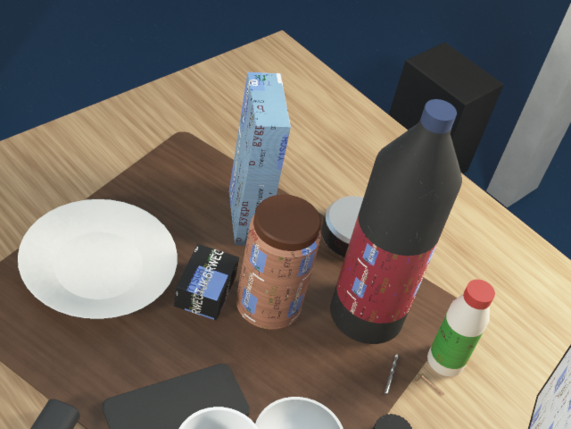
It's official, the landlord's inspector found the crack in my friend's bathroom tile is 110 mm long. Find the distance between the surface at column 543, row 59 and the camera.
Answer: 3079 mm.
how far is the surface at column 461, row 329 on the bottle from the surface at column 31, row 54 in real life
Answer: 2060 mm.
